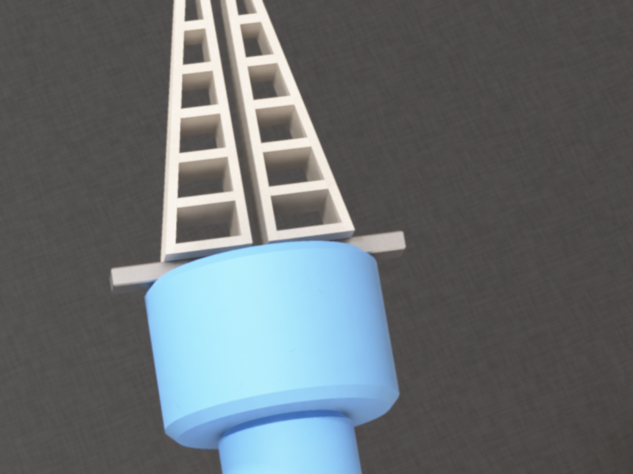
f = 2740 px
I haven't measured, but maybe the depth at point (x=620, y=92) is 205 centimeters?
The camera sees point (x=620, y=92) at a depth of 185 centimeters.
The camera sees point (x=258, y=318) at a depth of 84 centimeters.
